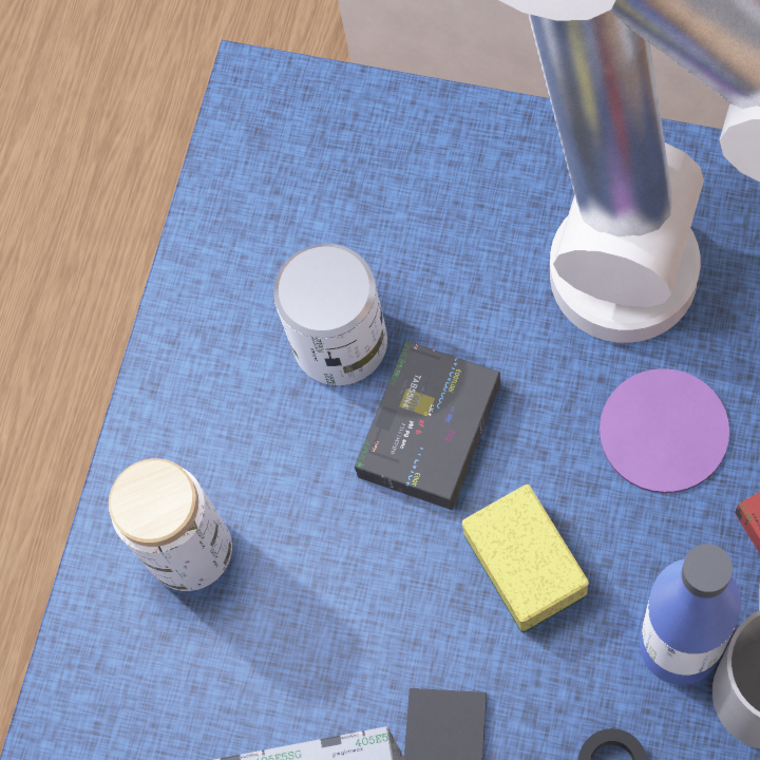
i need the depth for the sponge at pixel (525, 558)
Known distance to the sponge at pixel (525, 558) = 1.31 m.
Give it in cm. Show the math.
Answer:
Distance from the camera ~ 131.0 cm (as stated)
So the depth is 131.0 cm.
